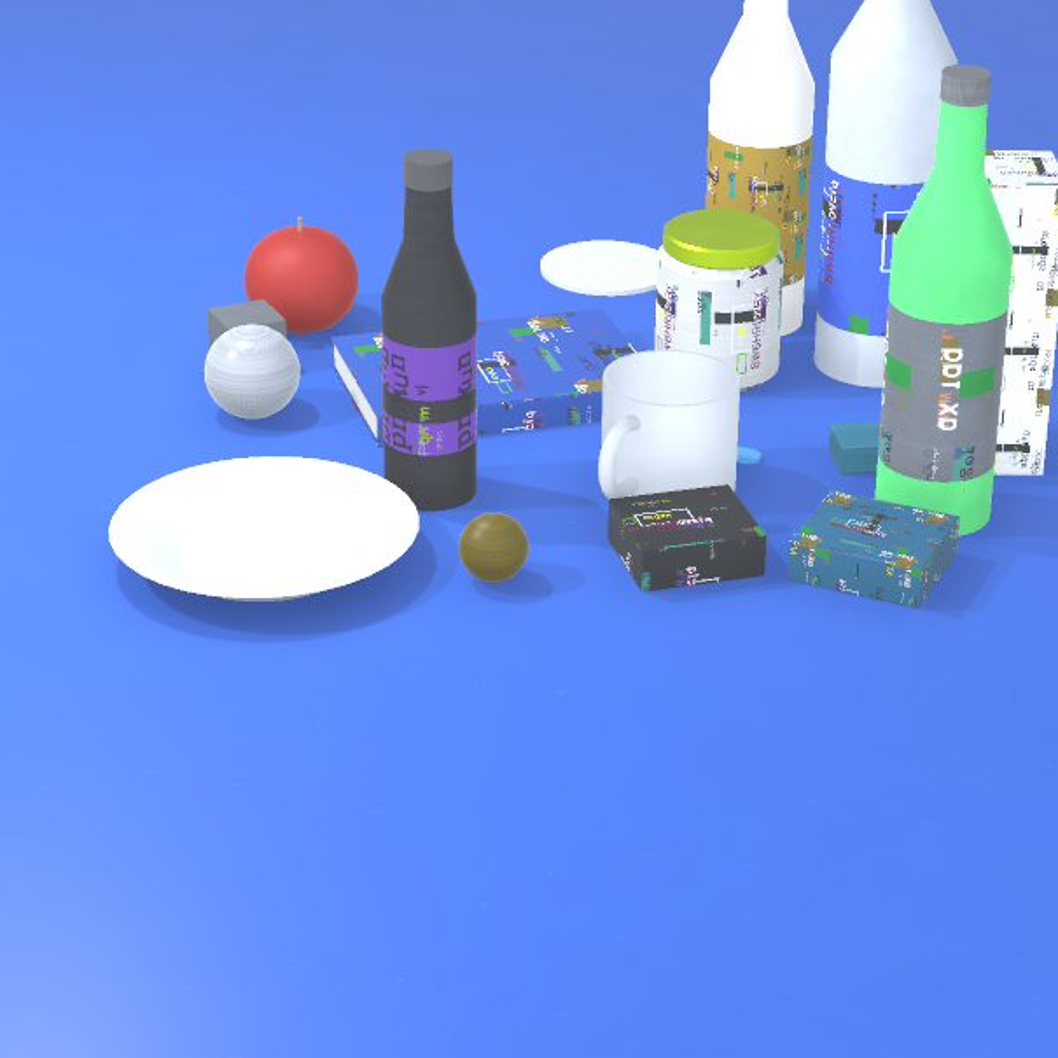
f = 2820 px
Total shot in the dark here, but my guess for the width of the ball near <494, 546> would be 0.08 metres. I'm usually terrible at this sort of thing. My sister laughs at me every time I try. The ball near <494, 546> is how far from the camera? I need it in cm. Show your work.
True span ≈ 4.1 cm
Edge pixels: (459, 547), (527, 547)
Span in the image = 527 − 459 = 68 px
Depth = focal length × true span / span in the image = 2820 × 4.1 / 68 = 170.0 cm
